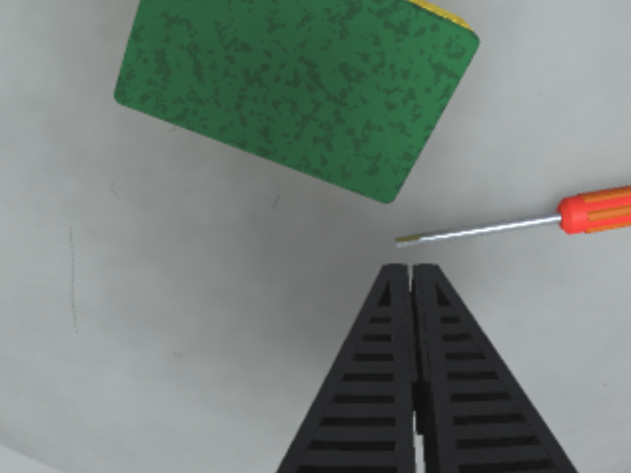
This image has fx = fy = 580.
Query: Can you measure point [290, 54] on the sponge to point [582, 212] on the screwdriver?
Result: I'd say 0.134 metres.
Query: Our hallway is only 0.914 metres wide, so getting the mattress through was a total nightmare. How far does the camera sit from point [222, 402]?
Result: It's about 0.318 metres away.
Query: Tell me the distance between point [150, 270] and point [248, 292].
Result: My estimate is 0.047 metres.
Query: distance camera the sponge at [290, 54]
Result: It's about 0.181 metres away.
